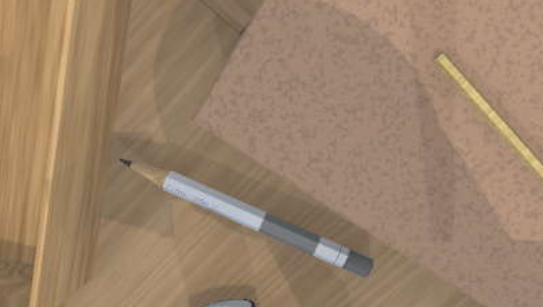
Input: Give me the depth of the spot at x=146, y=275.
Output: Approximately 25.7 cm.
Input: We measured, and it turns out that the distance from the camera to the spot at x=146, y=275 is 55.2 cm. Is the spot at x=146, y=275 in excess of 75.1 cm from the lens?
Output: No.
